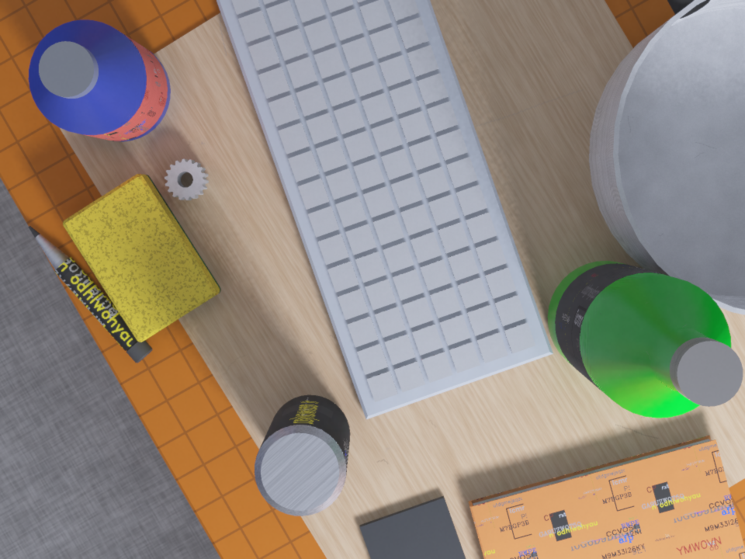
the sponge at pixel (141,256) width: 6 centimetres
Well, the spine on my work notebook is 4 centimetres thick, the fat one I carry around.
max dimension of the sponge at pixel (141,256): 9 centimetres
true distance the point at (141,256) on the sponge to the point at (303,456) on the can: 18 centimetres
